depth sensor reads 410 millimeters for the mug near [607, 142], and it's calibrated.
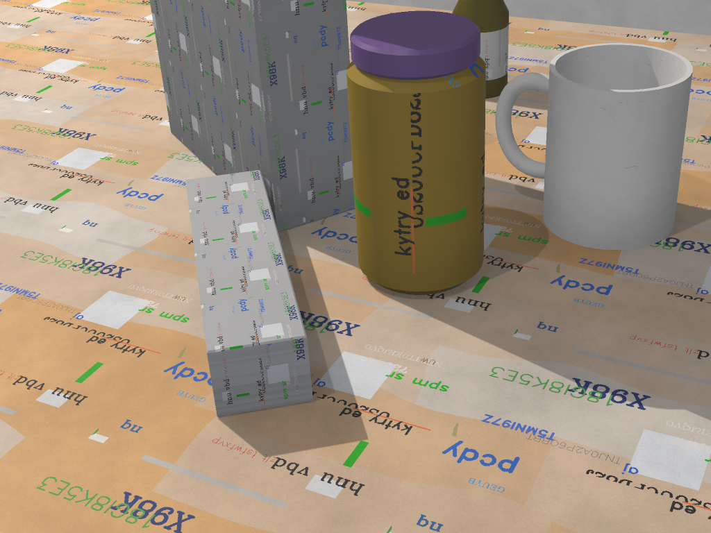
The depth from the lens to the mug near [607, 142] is 410 millimeters.
